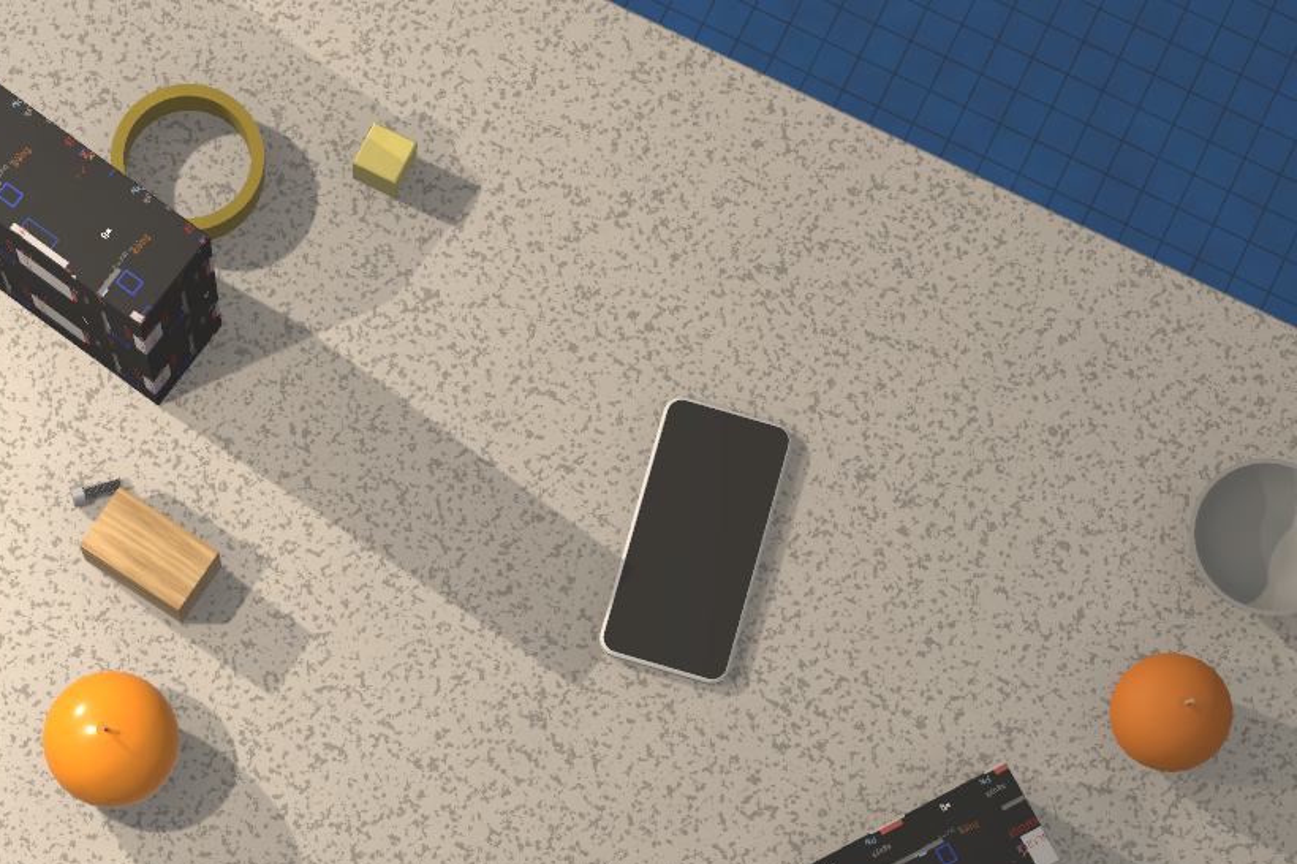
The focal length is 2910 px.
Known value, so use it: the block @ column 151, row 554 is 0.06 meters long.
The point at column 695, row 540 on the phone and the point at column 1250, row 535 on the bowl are 0.26 meters apart.
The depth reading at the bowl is 1.38 meters.
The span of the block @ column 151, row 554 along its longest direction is 0.06 meters.
